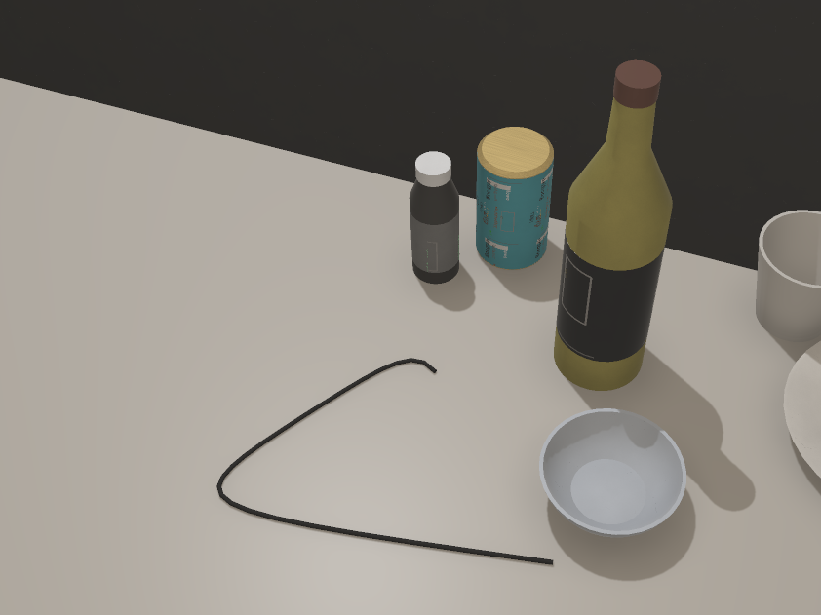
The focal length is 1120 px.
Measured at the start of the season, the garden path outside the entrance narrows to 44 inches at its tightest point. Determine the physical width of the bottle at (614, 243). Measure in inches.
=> 2.9 inches.
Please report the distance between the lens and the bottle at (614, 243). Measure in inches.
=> 31.6 inches.
